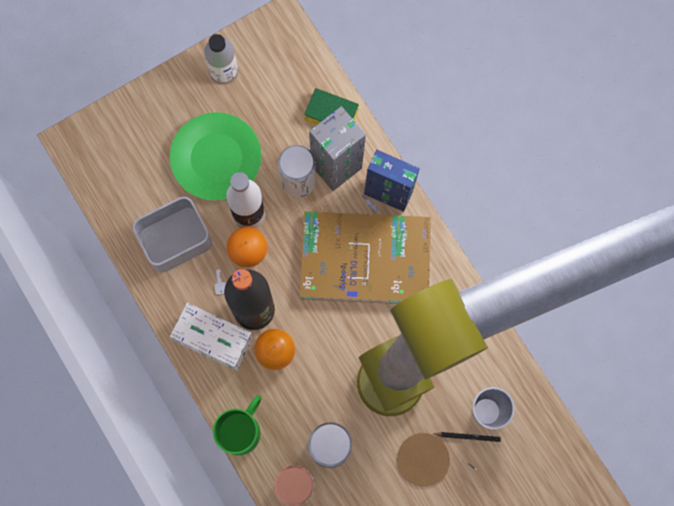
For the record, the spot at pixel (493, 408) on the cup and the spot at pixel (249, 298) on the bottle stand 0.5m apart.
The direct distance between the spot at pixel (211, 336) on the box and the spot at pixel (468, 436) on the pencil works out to 0.48m.
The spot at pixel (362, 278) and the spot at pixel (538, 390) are 0.37m apart.
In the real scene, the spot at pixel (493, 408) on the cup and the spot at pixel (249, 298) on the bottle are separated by 0.5m, point to point.
